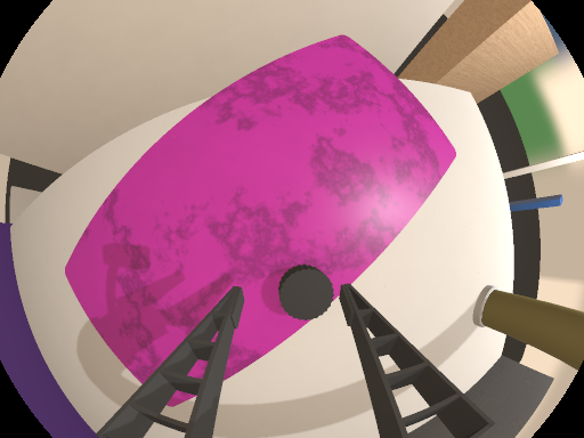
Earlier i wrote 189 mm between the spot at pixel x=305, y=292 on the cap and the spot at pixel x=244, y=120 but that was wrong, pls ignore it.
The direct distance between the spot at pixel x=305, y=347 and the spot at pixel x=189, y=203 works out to 229 mm.
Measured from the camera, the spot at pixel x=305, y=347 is 222 mm away.
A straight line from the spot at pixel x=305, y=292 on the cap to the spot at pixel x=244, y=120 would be 216 mm long.
